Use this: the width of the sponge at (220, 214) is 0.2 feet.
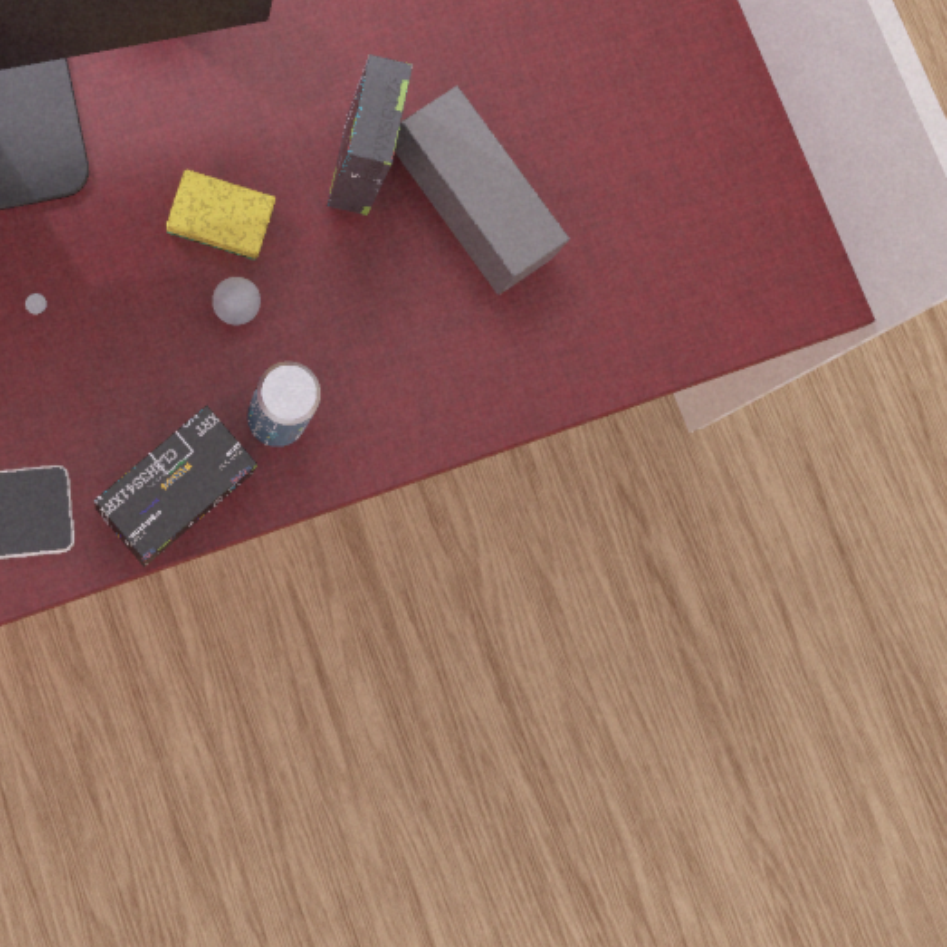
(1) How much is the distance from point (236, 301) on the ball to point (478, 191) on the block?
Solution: 0.8 feet
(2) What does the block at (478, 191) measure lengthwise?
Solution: 0.6 feet
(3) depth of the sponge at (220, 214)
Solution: 6.1 feet
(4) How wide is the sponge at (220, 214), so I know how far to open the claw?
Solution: 0.2 feet
